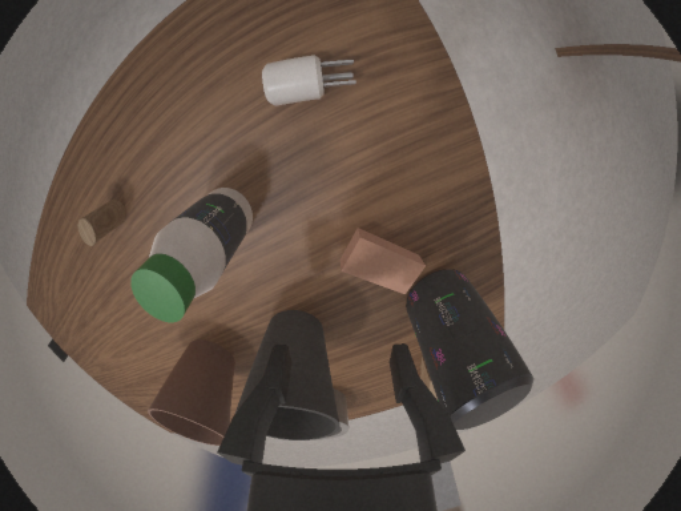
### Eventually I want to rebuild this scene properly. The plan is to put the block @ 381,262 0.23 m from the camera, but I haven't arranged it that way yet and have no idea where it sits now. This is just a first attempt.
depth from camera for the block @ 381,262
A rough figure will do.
Its depth is about 0.18 m.

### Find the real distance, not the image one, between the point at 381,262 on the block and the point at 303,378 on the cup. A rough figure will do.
Close to 0.1 m.

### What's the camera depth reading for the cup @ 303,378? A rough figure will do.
Its depth is about 0.15 m.

